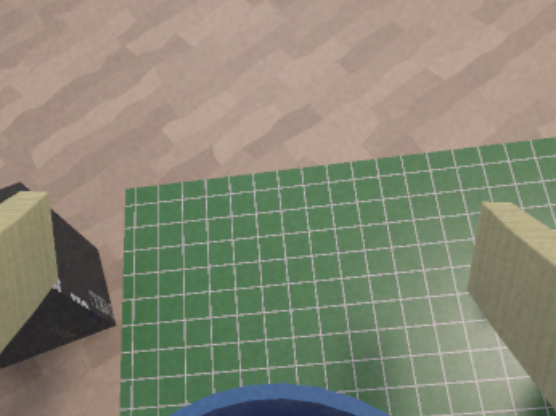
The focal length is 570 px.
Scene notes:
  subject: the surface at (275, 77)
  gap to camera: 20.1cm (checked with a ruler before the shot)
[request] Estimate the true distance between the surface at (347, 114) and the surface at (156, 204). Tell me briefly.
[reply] The segment joining the surface at (347, 114) and the surface at (156, 204) has a length of 7cm.
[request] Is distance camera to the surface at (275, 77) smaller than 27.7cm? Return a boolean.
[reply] True
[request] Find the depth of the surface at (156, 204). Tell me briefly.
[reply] Measured from the camera, the surface at (156, 204) is 18.5cm away.
